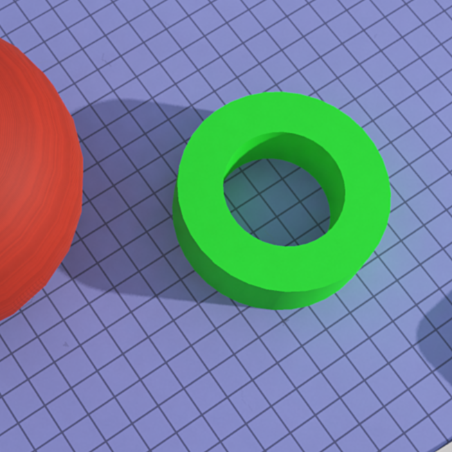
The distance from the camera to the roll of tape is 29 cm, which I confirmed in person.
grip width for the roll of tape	5.5 cm
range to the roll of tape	29 cm
